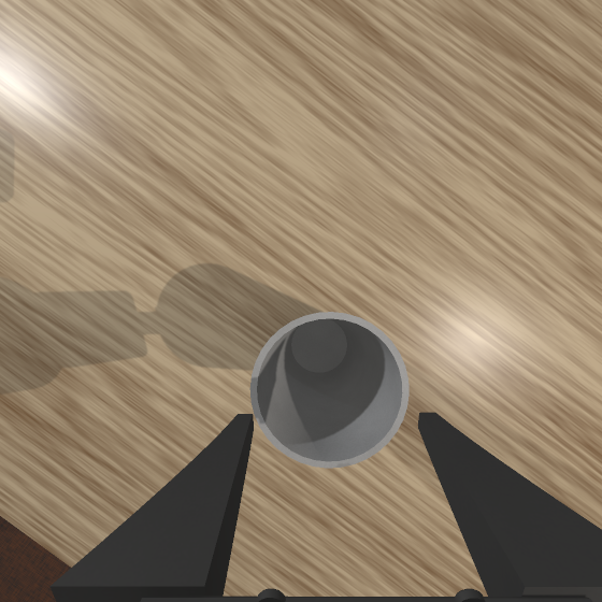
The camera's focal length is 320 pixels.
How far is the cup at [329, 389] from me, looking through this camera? The depth is 216 millimeters.
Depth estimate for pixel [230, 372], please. Looks like 254 millimeters.
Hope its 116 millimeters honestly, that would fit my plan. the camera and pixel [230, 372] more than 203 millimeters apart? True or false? True.
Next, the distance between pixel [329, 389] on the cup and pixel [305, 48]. Just about 250 millimeters.
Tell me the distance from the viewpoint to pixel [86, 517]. Depth: 262 millimeters.
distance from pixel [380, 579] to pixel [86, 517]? Somewhere around 244 millimeters.
